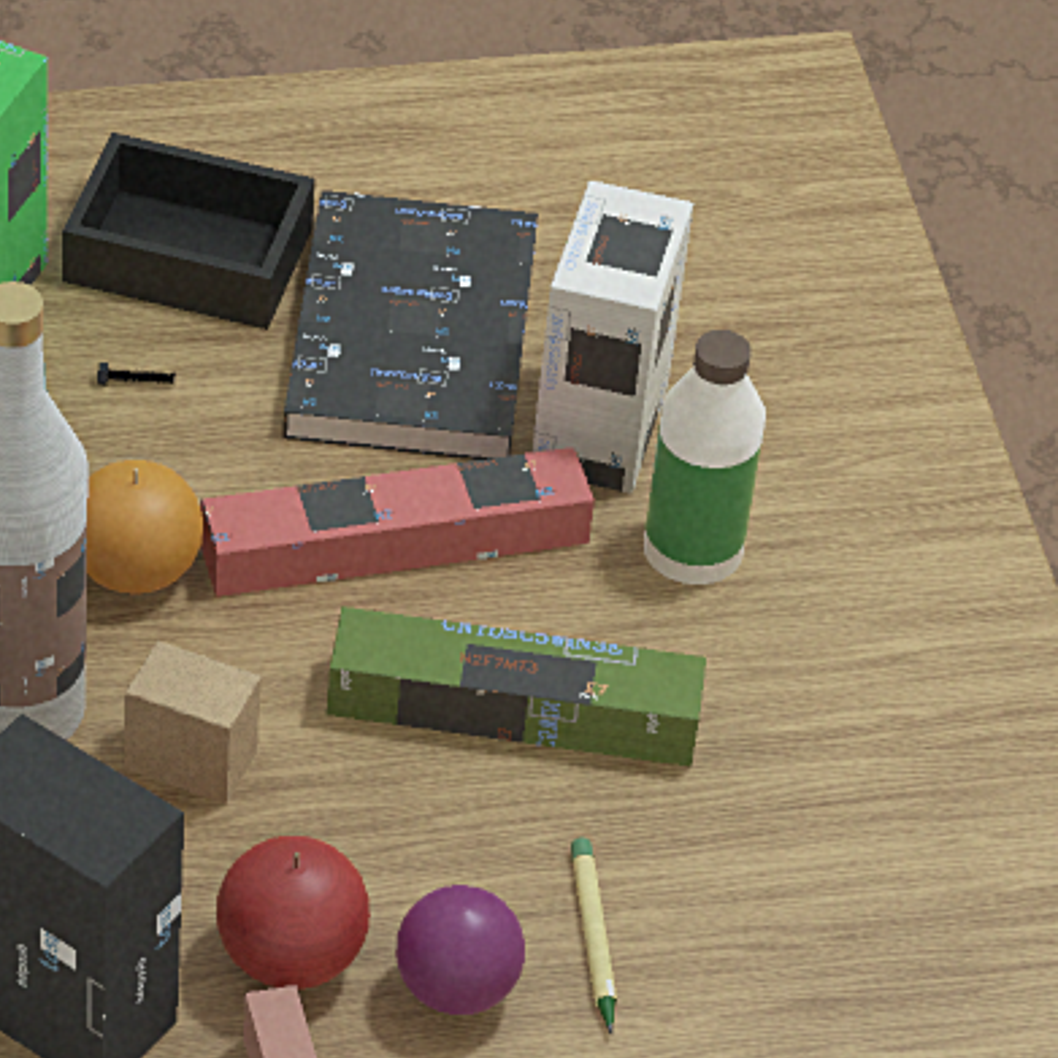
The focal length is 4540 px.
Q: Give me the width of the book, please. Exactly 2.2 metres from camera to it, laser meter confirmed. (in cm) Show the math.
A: Distance from the camera: about 220.0 cm, as given
Edges: (301, 313), (524, 338)
Apparent size = sqrt((524 - 301)^2 + (338 - 313)^2) = 224 px
True size = distance from the camera * apparent size / focal length = 220.0 * 224 / 4540 = 10.9 cm
